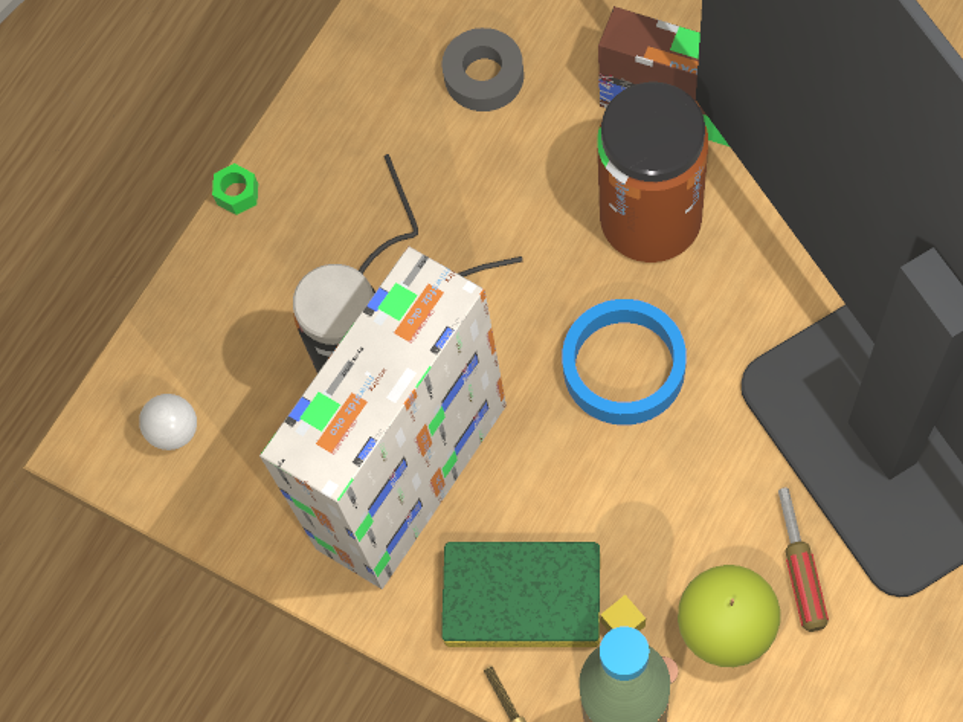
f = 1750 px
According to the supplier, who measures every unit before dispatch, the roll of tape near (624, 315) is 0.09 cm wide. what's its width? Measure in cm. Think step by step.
0.09 cm can't be right, so I'll go by the picture.
Distance: about 133.5 cm
Opposite edges: (562, 362), (686, 362)
Size in pixels = 686 - 562 = 124 px
Real size = distance * size in pixels / focal length = 133.5 * 124 / 1750 = 9.5 cm
